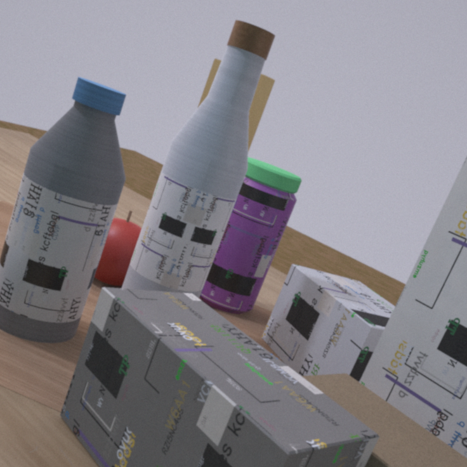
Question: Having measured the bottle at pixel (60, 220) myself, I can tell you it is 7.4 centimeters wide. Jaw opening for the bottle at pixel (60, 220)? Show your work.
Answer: Actual size ≈ 7.4 cm (as stated)
No estimate is needed, so the answer is 7.4 cm.
